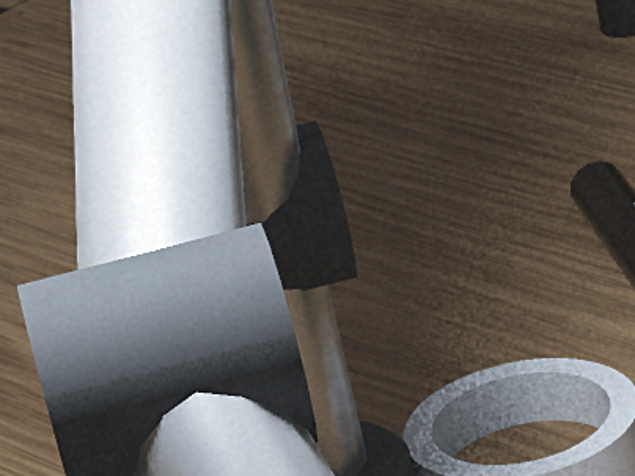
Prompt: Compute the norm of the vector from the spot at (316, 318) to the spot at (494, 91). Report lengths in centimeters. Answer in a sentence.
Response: A straight line from the spot at (316, 318) to the spot at (494, 91) would be 46 cm long.

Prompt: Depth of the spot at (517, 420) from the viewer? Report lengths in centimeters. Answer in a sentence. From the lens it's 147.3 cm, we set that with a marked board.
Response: The spot at (517, 420) has a depth from the camera of 147.3 cm.

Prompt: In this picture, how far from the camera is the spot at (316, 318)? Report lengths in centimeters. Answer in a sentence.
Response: In camera coordinates, the spot at (316, 318) has a depth of 135.9 cm.

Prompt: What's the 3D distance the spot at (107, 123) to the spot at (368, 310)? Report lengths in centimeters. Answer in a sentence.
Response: The spot at (107, 123) and the spot at (368, 310) are 60.2 cm apart.

